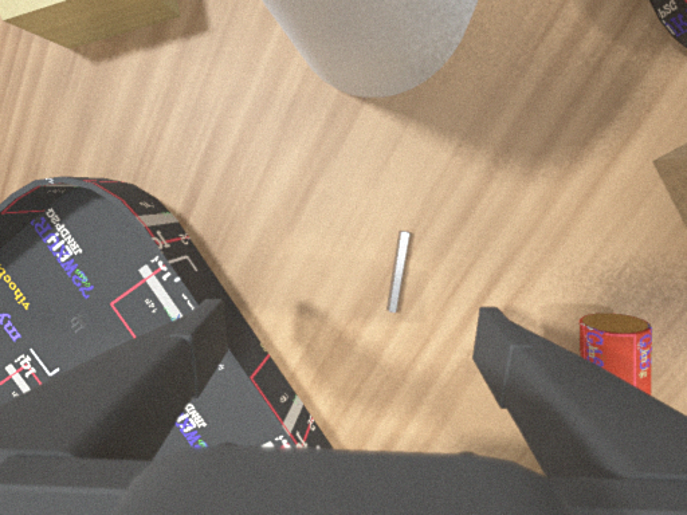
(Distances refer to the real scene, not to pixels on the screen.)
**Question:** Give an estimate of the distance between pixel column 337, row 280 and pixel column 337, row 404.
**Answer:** roughly 5.9 cm

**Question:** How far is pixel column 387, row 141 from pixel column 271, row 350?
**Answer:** Approximately 10.5 cm.

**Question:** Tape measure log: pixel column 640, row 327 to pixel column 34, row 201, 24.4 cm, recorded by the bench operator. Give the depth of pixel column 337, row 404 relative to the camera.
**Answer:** 16.3 cm.

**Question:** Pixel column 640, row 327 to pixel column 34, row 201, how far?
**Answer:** I get 24.4 cm.

